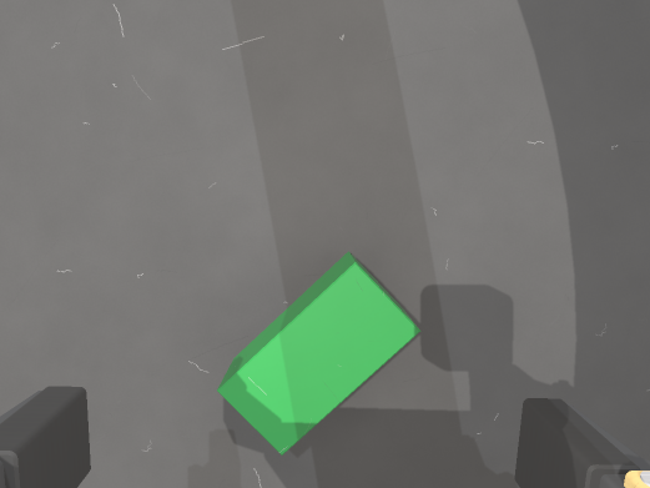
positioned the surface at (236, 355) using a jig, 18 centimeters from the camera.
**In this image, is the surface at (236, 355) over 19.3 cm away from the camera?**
no

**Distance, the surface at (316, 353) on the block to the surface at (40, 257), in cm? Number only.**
12.4

